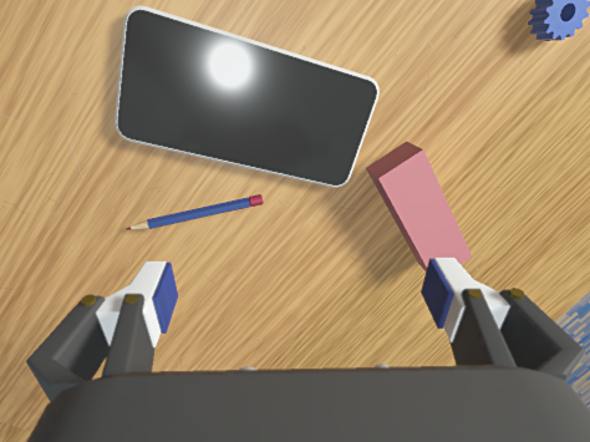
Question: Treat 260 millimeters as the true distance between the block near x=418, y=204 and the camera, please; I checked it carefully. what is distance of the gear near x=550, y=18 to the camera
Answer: 235 millimeters

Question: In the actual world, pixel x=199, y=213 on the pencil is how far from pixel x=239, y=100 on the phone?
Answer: 80 millimeters

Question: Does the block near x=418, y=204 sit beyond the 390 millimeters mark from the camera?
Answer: no

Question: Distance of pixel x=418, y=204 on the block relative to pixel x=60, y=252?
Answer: 252 millimeters

